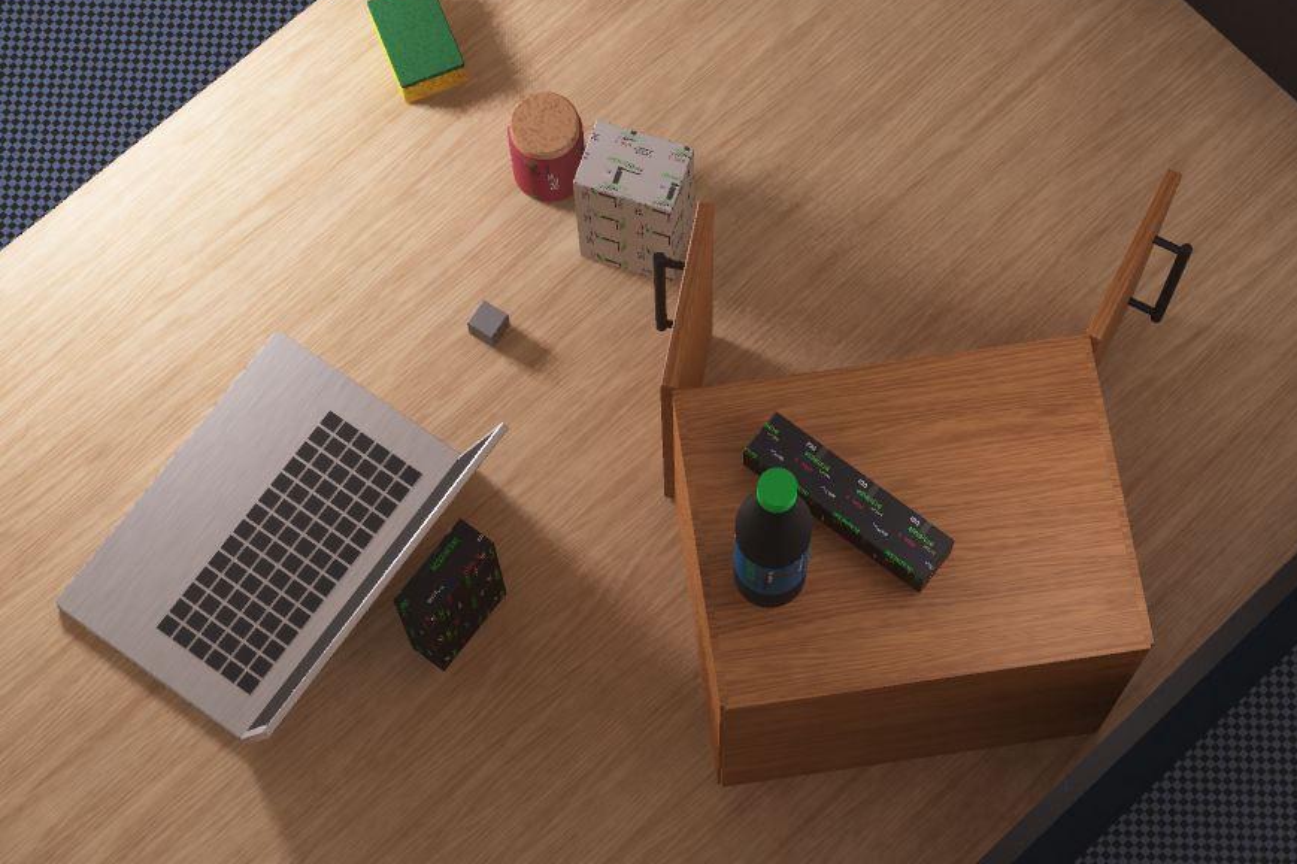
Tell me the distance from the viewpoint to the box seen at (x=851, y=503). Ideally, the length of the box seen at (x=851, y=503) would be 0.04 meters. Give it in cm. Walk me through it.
Physical span ≈ 18.4 cm
Opposite edges: (757, 436), (938, 568)
Span in pixels = √((938 - 757)² + (568 - 436)²) = 224 px
Focal length ≈ 2660 px
Depth = focal length · physical span / span in pixels = 2660 · 18.4 / 224 = 218.5 cm
